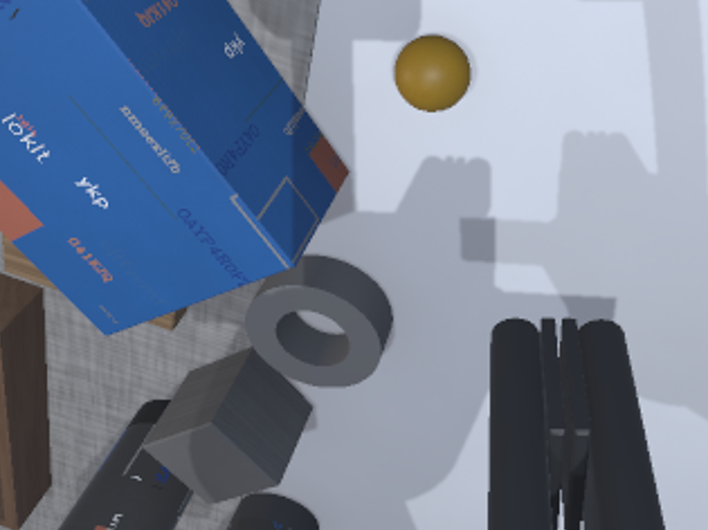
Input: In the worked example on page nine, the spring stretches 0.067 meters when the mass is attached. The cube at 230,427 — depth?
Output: 0.338 meters
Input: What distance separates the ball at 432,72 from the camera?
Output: 0.219 meters
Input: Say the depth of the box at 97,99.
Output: 0.219 meters
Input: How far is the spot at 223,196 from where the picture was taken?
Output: 0.229 meters
